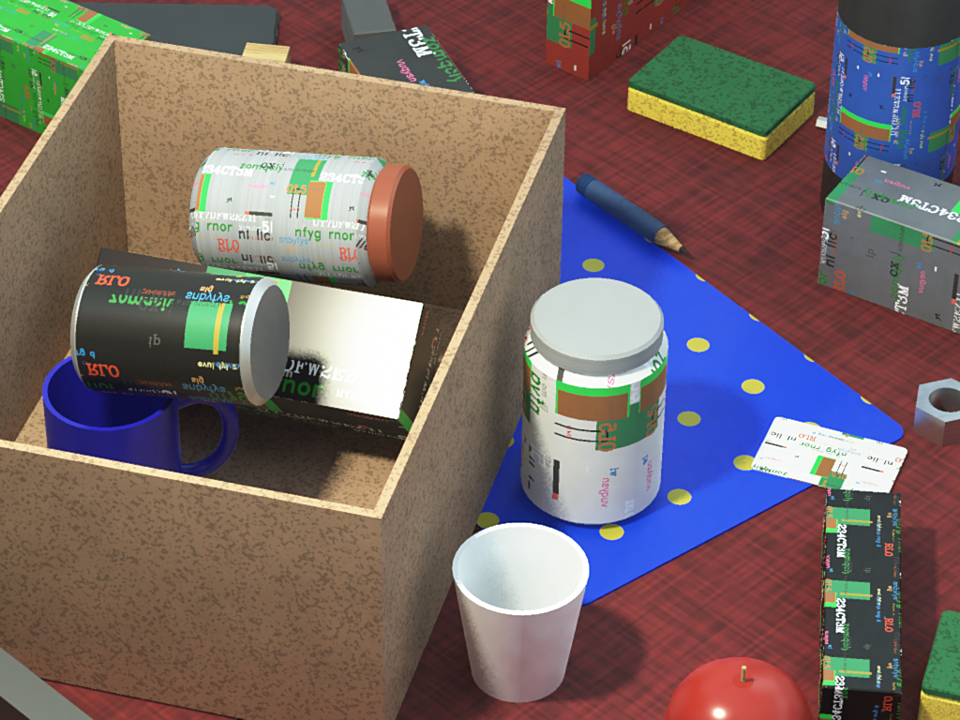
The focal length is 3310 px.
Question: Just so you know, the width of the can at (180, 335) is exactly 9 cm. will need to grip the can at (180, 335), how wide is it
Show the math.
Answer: True size = 9.0 cm (given)
So the width is 9.0 cm.
